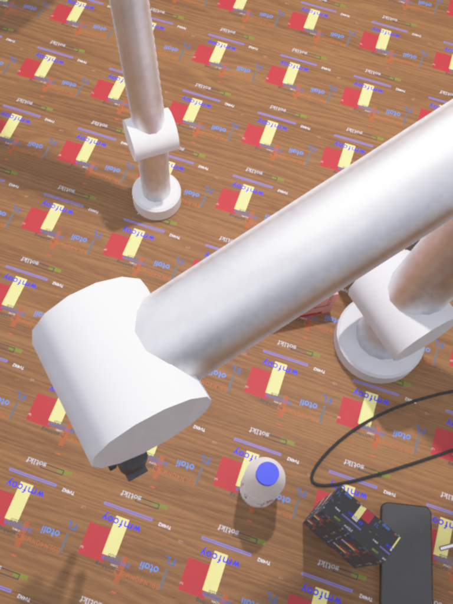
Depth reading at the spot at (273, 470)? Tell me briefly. About 884 mm.
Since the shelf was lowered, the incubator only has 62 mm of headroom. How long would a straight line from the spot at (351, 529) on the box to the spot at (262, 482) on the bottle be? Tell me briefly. Roughly 126 mm.
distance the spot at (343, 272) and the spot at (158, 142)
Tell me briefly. 552 mm
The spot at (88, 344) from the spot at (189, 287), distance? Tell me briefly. Close to 89 mm.
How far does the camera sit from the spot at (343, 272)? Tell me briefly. Close to 530 mm.
